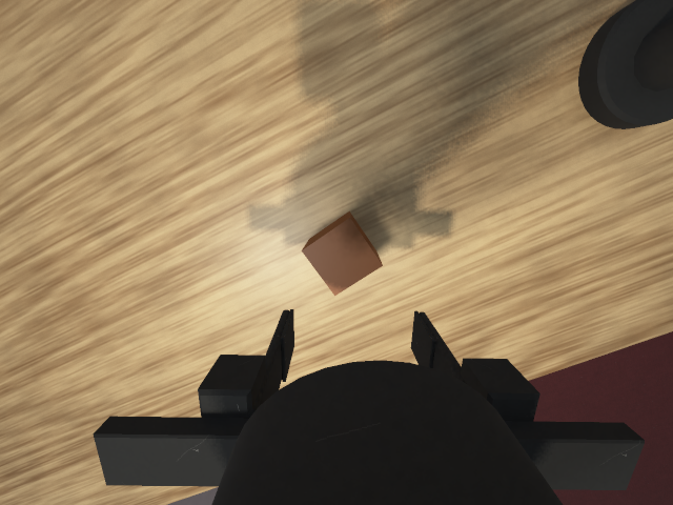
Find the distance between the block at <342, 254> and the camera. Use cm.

21.5 centimeters

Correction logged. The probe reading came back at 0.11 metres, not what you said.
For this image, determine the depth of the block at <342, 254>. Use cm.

11 centimeters

